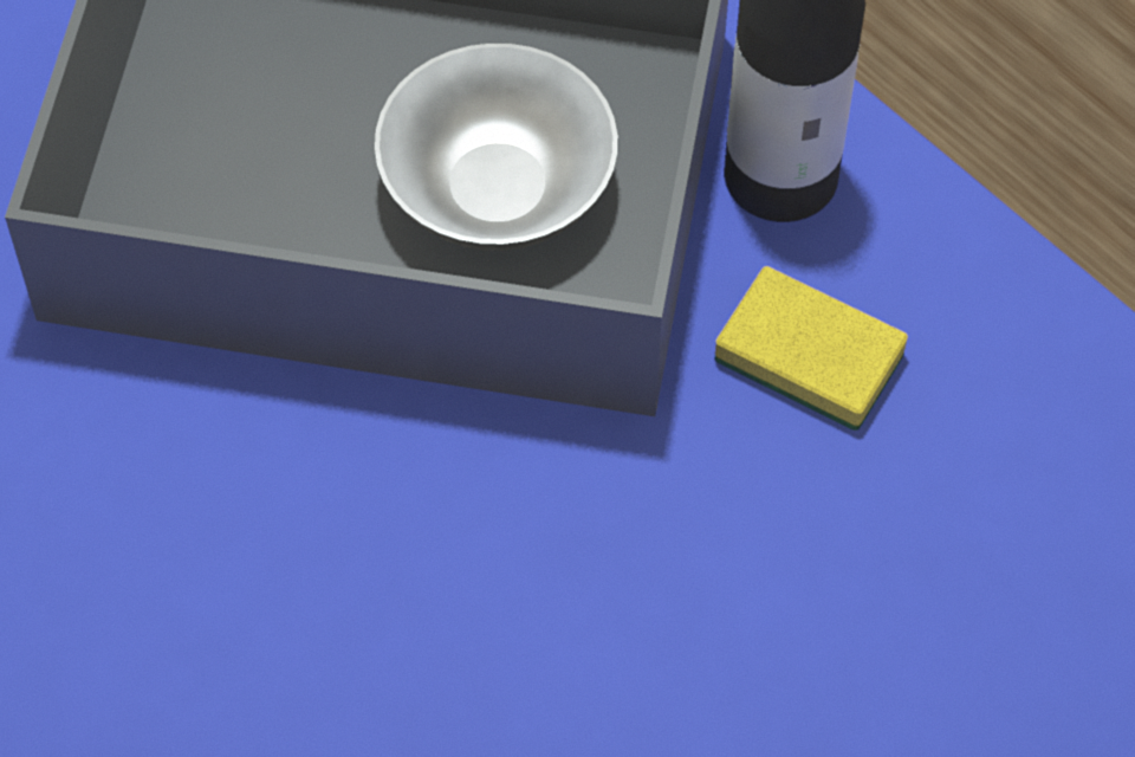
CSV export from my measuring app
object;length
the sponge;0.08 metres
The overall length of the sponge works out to 0.08 metres.
